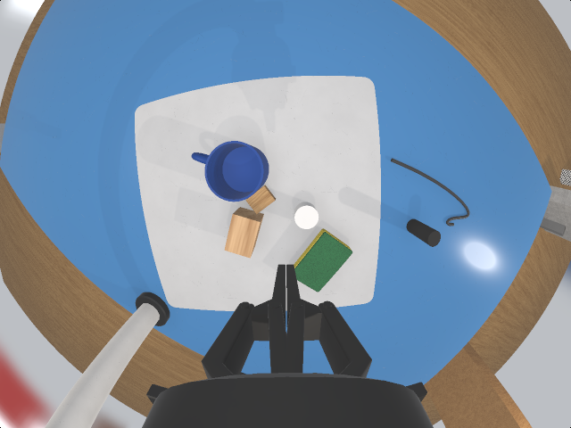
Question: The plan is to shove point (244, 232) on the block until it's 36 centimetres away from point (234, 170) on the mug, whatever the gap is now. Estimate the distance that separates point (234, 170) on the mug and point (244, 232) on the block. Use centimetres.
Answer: Roughly 10.4 centimetres.

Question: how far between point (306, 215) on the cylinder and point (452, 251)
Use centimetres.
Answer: 34.5 centimetres

